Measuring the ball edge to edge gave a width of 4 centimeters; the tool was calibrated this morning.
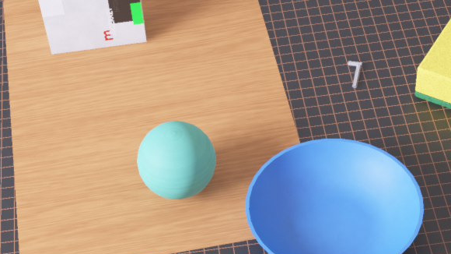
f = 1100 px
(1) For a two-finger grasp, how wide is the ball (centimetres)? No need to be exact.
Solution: 4
